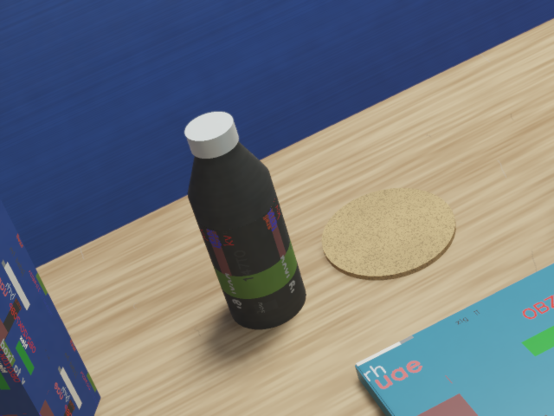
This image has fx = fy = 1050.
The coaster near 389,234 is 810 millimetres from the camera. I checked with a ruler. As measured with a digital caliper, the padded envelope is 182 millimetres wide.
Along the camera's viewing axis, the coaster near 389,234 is 810 millimetres out.
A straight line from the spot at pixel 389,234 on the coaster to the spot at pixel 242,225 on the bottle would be 150 millimetres long.
